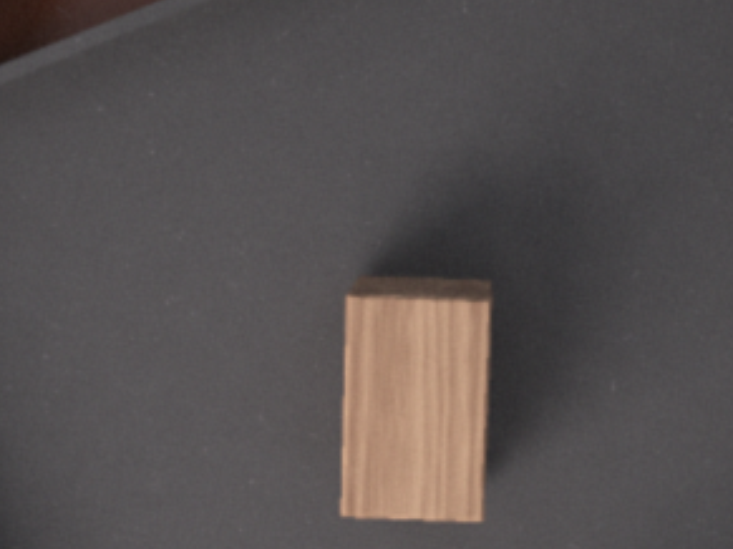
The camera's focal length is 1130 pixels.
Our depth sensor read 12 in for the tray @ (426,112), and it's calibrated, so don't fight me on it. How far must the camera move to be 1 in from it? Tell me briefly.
It works out to 11 in.
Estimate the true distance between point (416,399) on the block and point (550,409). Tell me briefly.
It comes to 2 in.
